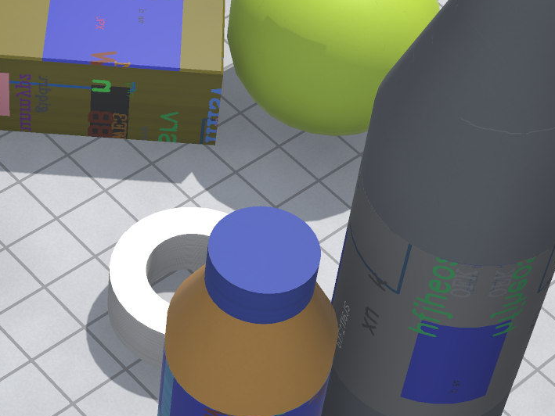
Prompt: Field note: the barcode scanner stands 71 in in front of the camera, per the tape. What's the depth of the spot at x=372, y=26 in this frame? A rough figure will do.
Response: 22 in.

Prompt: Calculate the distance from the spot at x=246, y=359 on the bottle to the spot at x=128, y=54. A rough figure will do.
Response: 7 in.

